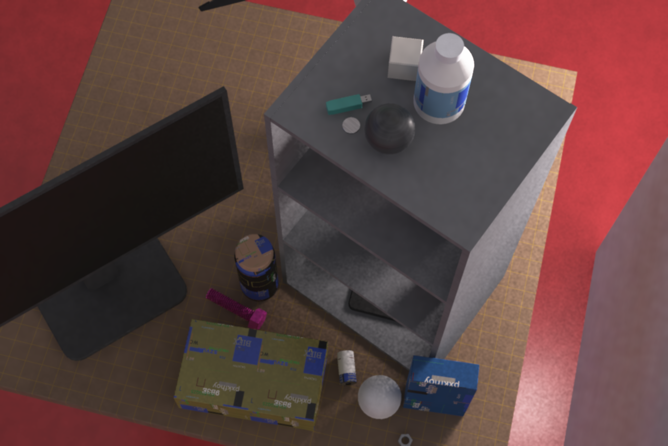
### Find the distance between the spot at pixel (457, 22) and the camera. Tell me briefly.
Around 2.93 meters.

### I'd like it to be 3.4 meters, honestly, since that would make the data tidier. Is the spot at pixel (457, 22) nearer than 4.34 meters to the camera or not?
yes

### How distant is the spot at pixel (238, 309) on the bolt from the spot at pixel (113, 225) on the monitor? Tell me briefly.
Looks like 0.263 meters.

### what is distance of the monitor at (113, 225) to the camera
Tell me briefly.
1.625 meters or so.

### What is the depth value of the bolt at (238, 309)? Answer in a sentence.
I'd say 1.778 meters.

